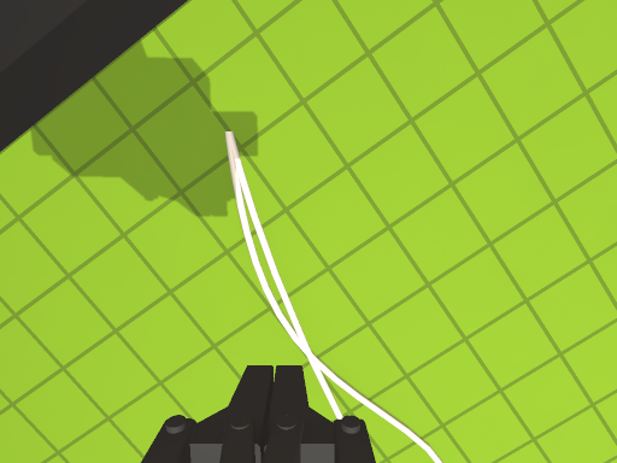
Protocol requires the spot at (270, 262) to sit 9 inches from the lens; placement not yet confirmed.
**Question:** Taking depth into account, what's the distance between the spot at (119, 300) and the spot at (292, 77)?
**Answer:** Approximately 6.7 inches

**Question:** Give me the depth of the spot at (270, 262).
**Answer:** Approximately 9.4 inches

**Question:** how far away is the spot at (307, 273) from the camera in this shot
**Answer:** Approximately 9.6 inches

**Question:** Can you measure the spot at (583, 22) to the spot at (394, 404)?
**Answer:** Approximately 9.9 inches

